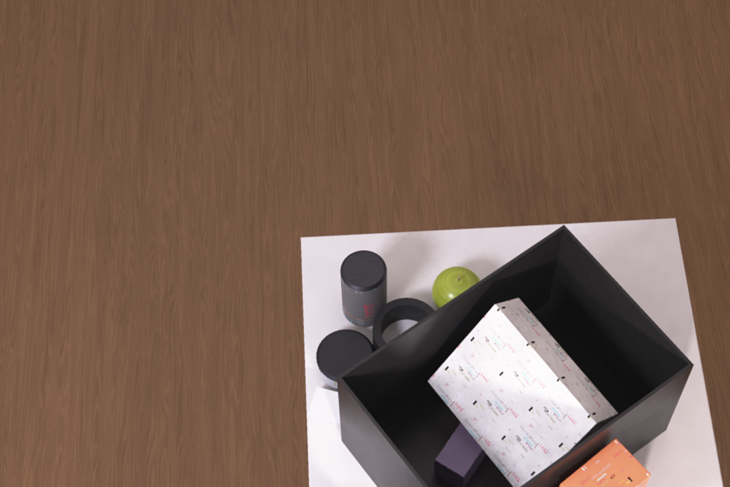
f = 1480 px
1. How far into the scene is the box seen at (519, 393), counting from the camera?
Around 1.96m
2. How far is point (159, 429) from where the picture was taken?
Around 2.88m
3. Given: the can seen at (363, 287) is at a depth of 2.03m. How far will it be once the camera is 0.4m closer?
1.63m
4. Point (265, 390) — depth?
Around 2.84m
